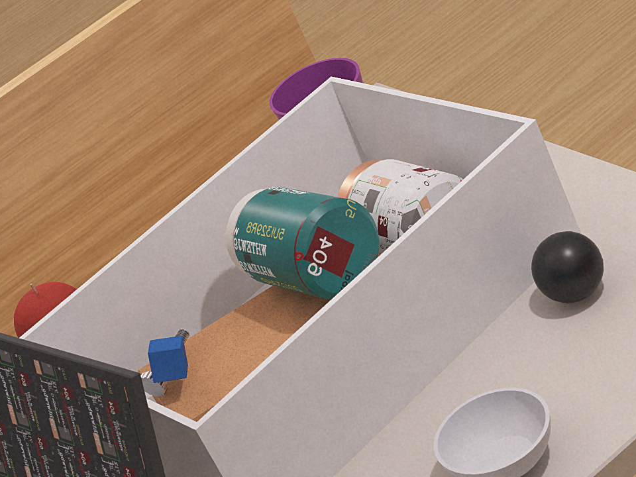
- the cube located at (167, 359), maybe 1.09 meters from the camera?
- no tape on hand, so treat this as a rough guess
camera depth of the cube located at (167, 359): 1.48 meters.
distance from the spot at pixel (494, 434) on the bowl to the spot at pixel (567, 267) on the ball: 0.15 meters.
